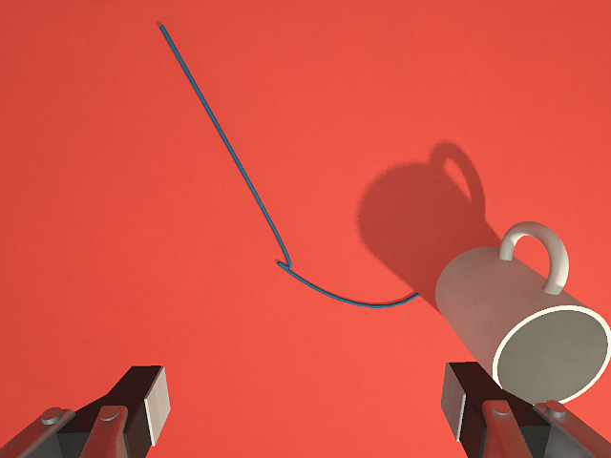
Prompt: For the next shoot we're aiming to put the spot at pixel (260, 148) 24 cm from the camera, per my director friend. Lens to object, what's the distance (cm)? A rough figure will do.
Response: 28 cm.

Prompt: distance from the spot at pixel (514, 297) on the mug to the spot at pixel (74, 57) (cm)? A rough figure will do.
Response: 32 cm.

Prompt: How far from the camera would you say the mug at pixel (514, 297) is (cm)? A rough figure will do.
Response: 25 cm.

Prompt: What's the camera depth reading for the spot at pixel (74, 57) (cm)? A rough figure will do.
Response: 25 cm.

